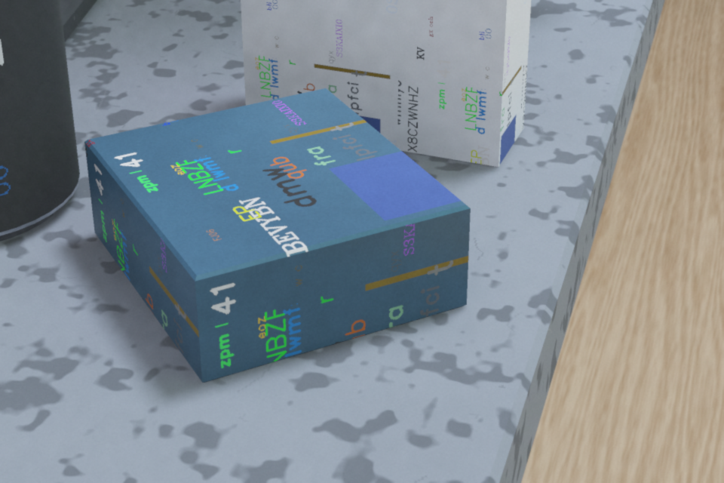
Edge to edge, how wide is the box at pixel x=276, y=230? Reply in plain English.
Something like 3.5 inches.
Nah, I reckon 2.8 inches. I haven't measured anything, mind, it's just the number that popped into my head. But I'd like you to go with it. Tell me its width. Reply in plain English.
It's about 3.5 inches across.
